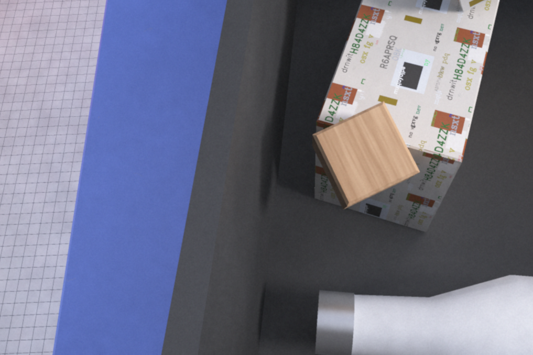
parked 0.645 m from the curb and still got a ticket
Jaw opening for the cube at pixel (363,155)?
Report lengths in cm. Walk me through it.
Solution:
Distance from the camera ≈ 23.6 cm
Edges: (326, 173), (401, 136)
Size in pixels = sqrt((401 - 326)^2 + (173 - 136)^2) = 84 px
Focal length ≈ 580 px
Physical size = distance from the camera * size in pixels / focal length = 23.6 * 84 / 580 = 3.4 cm
